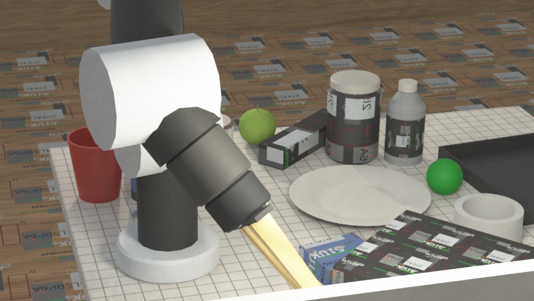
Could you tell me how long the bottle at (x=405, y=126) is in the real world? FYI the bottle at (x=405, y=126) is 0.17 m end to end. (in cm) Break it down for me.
Actual span ≈ 17.0 cm, as given
So the length is 17.0 cm.
